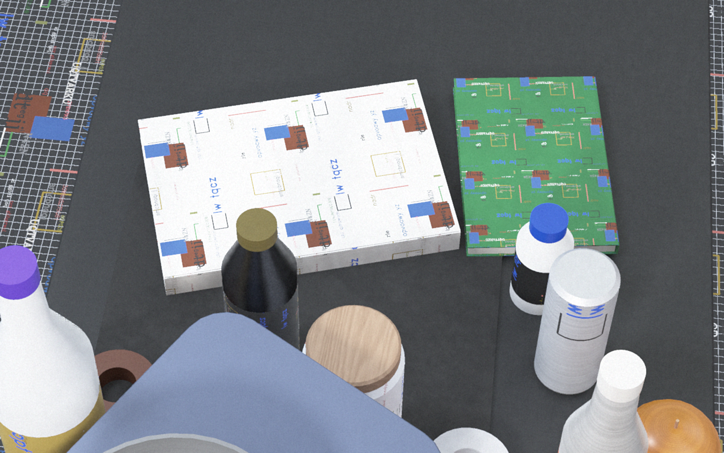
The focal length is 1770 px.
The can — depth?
around 1.32 meters

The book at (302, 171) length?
around 0.25 meters

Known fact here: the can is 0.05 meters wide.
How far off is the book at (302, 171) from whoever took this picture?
around 1.46 meters

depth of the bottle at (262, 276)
around 1.25 meters

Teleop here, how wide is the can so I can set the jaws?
0.05 meters

